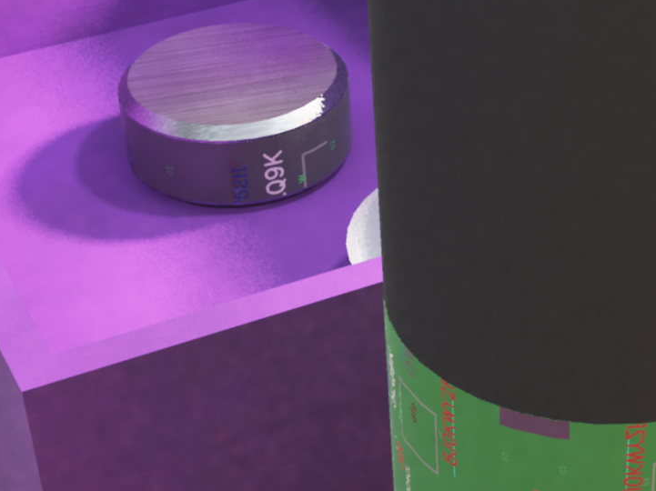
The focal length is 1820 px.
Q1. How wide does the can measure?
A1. 8.3 cm

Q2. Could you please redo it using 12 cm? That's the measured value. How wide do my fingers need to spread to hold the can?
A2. 12 cm

